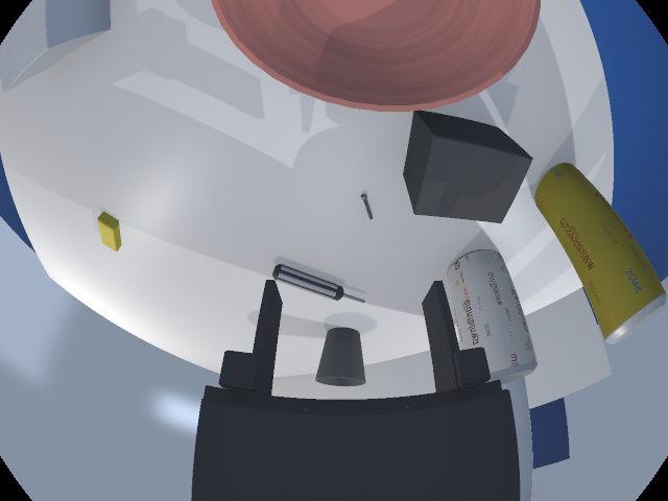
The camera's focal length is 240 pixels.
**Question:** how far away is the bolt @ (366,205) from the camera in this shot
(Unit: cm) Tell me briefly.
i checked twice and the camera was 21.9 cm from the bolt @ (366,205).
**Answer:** The camera is 21.9 cm from the bolt @ (366,205).

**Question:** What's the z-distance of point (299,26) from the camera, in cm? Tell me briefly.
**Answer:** The depth is 10.3 cm.

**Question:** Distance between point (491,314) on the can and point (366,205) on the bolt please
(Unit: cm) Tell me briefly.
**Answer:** Straight line: 16.3 cm.

